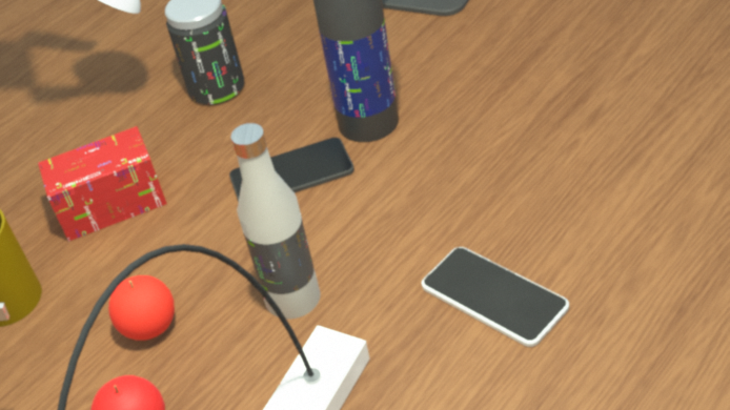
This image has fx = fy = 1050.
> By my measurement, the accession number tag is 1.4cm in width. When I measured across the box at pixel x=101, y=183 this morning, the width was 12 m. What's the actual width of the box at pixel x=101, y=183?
I think there's been a mix-up: it looks like 12.4cm, not 12 m.
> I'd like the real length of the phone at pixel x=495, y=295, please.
About 13.9cm
